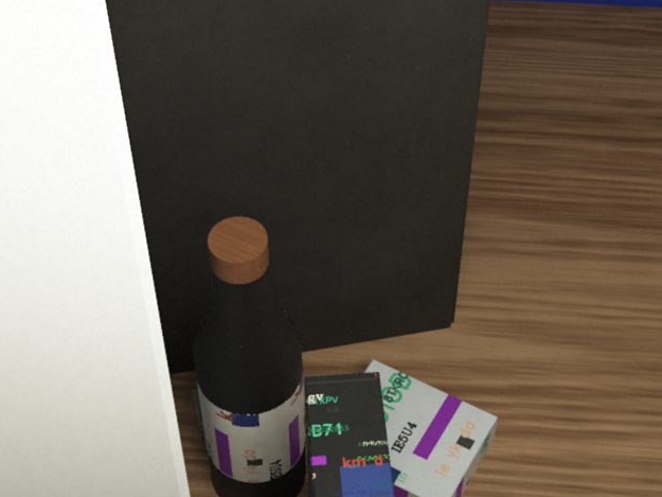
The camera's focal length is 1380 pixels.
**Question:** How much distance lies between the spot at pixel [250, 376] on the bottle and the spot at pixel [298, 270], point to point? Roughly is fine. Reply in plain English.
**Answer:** Roughly 5 inches.

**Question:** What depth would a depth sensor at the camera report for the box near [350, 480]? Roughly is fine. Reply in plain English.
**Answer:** It's roughly 26 inches from the lens.

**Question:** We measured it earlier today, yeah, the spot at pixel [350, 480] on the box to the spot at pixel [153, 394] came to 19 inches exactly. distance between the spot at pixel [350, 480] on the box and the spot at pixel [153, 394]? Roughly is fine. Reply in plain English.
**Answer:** I get 19 inches.

